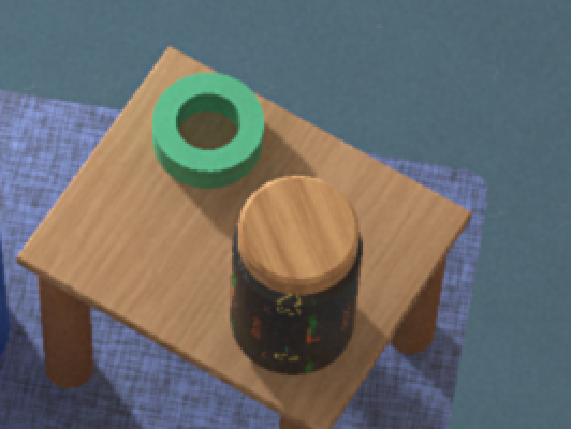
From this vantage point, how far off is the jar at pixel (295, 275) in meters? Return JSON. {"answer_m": 1.56}
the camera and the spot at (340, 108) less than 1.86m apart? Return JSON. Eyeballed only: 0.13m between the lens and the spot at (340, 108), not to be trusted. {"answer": false}
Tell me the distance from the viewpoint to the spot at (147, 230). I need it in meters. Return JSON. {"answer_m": 1.68}
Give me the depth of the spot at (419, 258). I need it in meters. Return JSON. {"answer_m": 1.68}
